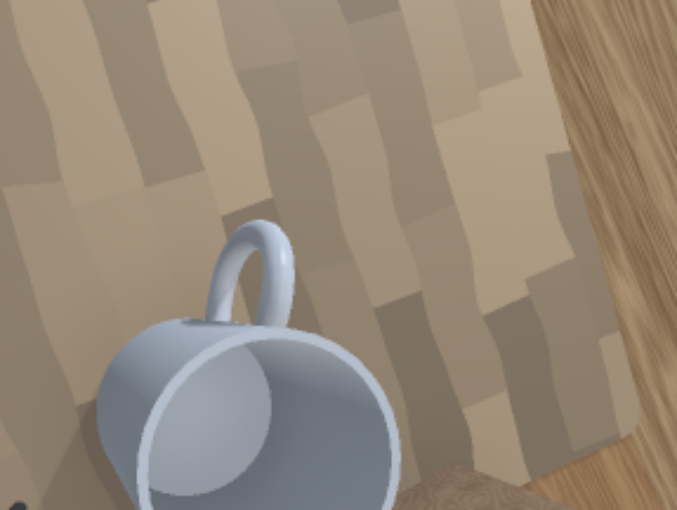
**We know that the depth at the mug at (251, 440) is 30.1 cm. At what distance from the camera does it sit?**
No need to estimate: it's 30.1 cm.

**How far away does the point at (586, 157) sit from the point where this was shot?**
The camera is 115.5 cm from the point at (586, 157).

